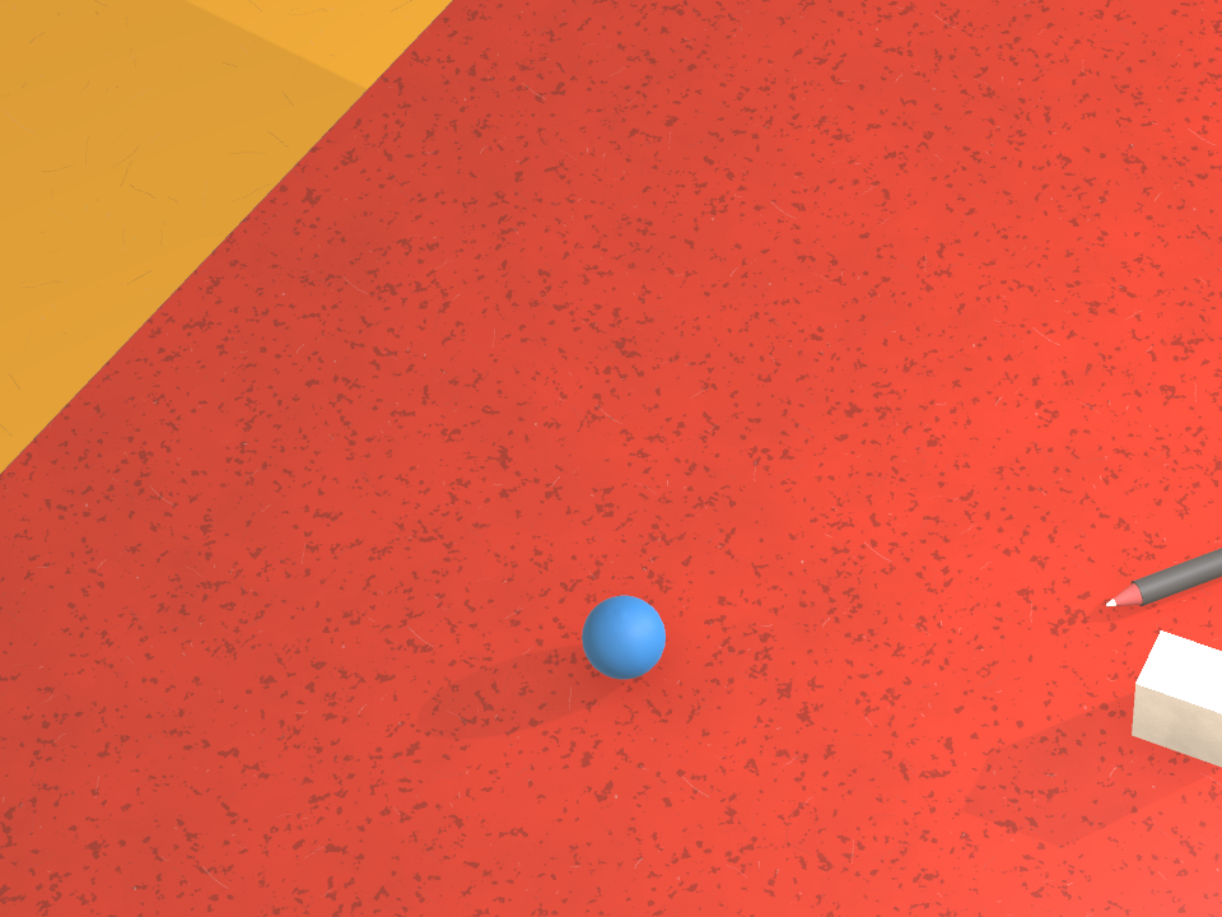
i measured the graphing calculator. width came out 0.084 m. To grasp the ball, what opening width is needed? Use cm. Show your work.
Depth ≈ 200.1 cm
Edges: (582, 638), (665, 638)
Size in the image = 665 − 582 = 83 px
Focal length ≈ 3940 px
Real size = depth × size in the image / focal length = 200.1 × 83 / 3940 = 4.2 cm
